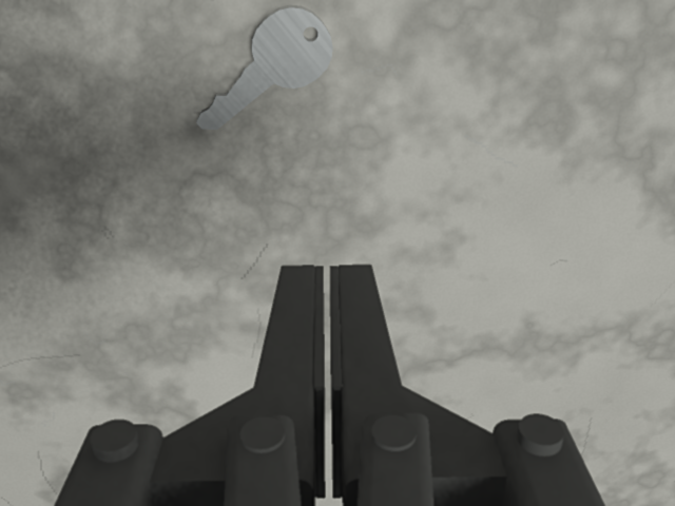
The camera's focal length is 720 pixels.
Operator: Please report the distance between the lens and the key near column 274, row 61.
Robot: 7.7 inches
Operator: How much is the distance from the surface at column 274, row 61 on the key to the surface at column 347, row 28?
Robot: 0.9 inches
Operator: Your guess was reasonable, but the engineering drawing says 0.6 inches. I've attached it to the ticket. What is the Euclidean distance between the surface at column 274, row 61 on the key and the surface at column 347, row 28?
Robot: 0.6 inches
